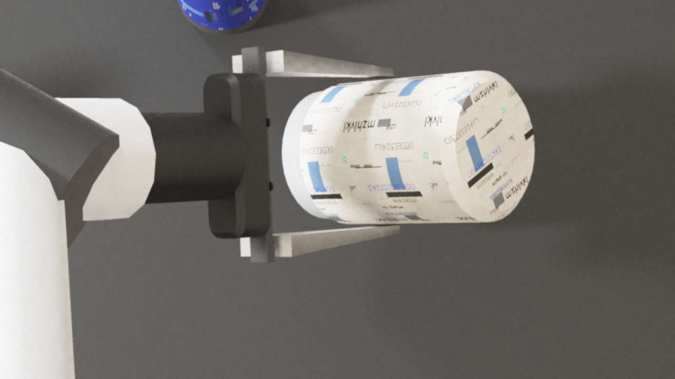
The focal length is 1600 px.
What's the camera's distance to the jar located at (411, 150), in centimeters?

89.5

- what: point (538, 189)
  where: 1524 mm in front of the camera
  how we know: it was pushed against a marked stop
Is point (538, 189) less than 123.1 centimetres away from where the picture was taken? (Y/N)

N

